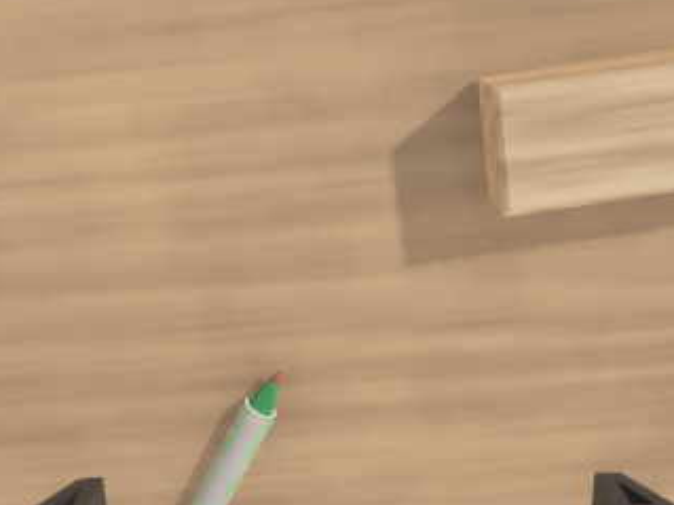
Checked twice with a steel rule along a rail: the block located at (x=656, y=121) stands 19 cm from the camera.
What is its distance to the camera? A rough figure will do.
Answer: 19 cm
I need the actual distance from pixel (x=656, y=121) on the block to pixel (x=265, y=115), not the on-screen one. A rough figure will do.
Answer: Approx. 9 cm
